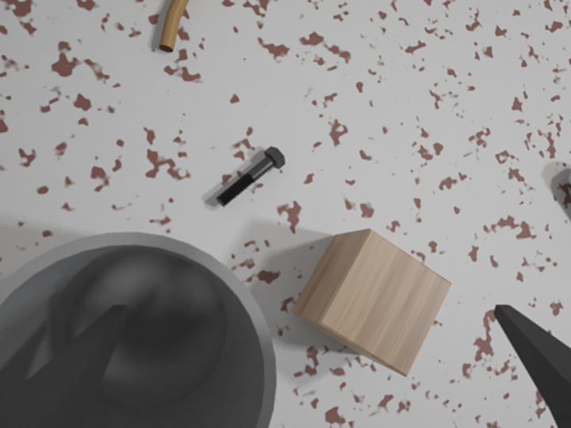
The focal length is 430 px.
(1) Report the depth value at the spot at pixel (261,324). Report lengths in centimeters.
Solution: 10.4 cm
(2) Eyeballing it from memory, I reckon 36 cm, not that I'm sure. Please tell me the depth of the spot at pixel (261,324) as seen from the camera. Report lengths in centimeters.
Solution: 10.4 cm
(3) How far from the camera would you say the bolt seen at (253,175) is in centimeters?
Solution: 19.2 cm
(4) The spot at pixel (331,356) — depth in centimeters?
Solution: 19.9 cm
